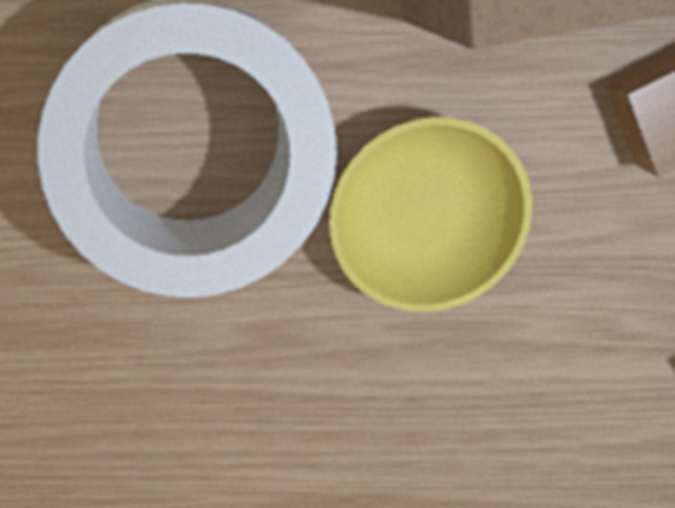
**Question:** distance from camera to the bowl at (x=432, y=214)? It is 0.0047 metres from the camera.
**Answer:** About 0.409 metres, going by the photo. Is 0.0047 metres a typo?

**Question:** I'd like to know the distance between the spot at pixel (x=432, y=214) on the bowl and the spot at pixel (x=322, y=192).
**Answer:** ~0.072 metres

